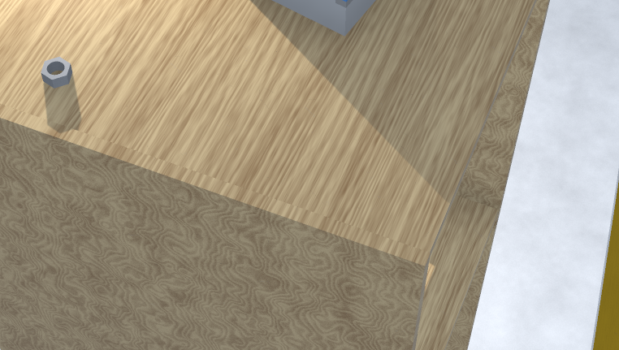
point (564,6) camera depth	137 cm
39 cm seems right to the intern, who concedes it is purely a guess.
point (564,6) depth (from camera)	137 cm
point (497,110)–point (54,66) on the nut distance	32 cm
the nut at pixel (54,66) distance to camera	59 cm
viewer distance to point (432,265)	85 cm
